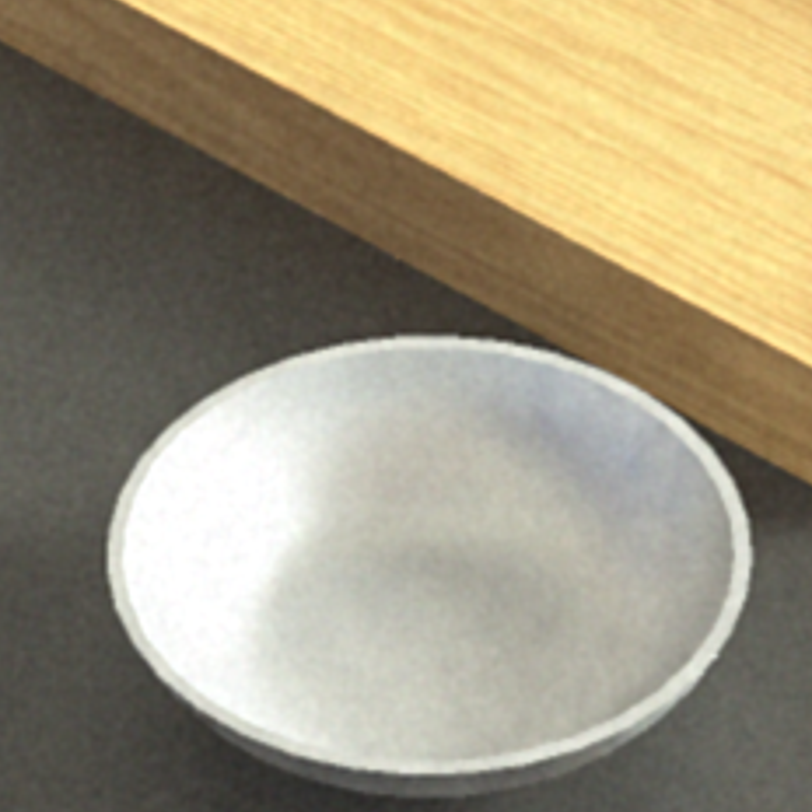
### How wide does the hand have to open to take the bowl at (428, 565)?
About 11.7 centimeters.

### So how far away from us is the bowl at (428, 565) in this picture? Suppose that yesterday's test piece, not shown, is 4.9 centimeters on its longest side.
About 80.4 centimeters.

